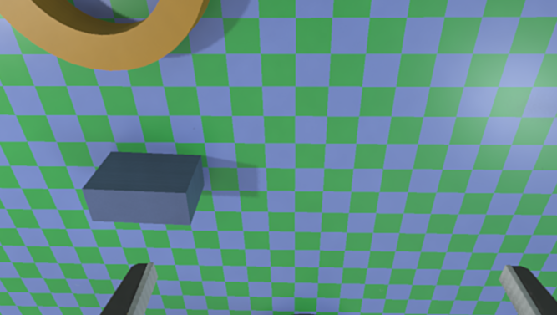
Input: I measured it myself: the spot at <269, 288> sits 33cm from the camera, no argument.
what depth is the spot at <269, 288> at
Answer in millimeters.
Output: 330
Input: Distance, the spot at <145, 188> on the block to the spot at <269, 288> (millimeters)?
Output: 160
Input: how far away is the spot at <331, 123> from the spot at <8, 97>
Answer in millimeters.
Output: 203
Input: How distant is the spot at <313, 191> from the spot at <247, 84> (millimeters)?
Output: 92
